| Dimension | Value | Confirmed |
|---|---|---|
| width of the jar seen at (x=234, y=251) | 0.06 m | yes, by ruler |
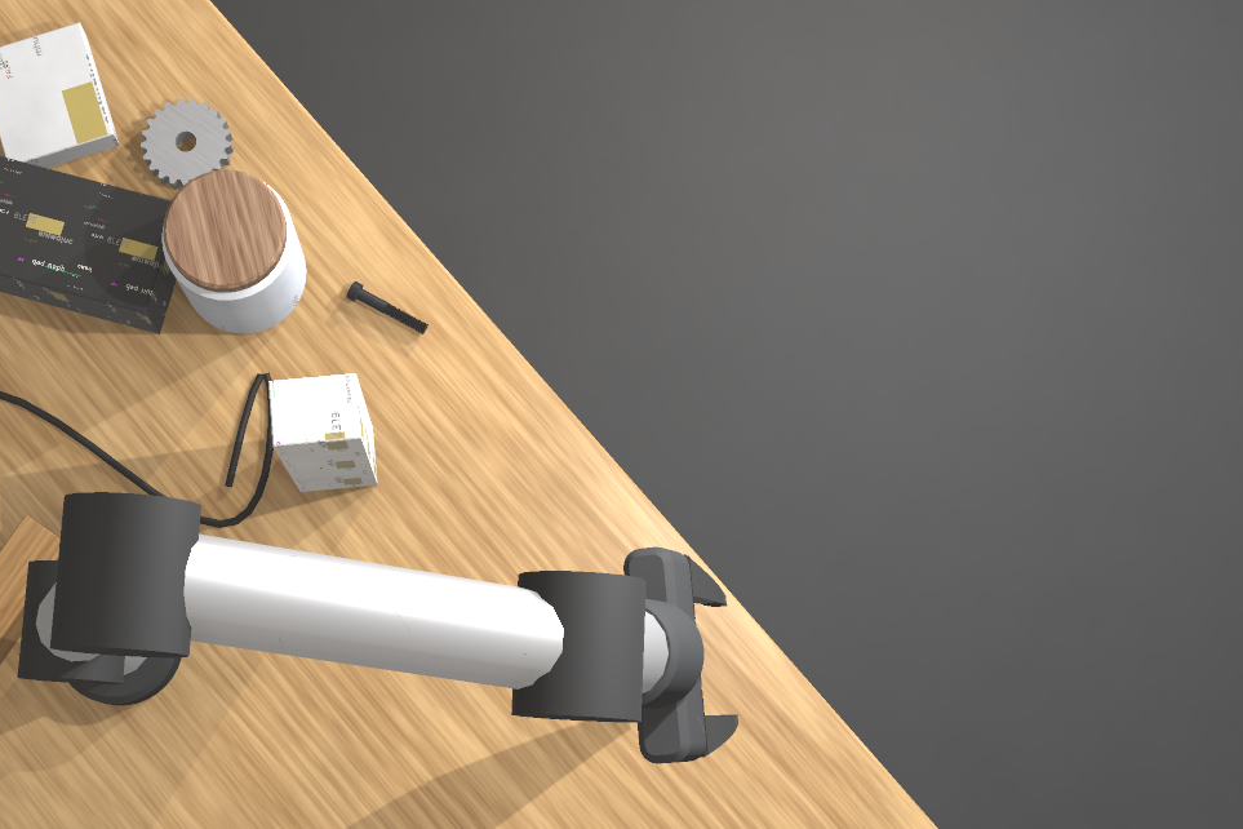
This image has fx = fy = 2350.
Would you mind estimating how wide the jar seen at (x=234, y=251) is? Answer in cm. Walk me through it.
Real size ≈ 6.0 cm (from the question)
No estimate is needed, so the answer is 6.0 cm.
